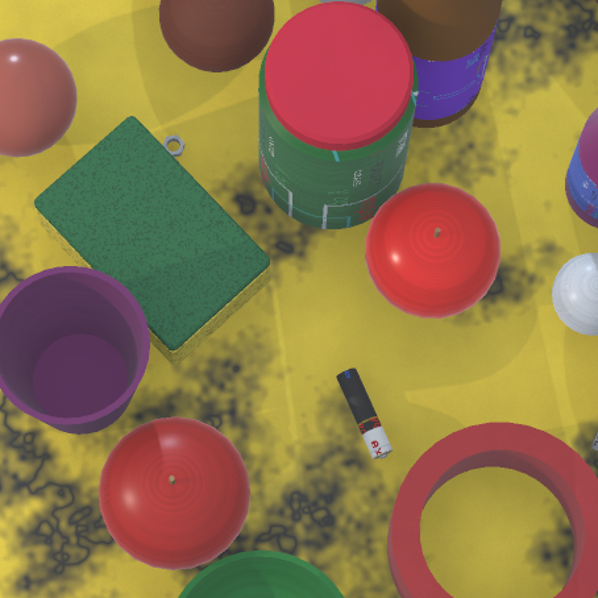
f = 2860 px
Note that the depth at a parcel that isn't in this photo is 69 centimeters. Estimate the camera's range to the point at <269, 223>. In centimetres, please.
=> 140 centimeters
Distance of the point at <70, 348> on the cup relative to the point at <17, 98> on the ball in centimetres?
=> 12 centimeters
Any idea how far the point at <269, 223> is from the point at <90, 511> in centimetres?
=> 17 centimeters
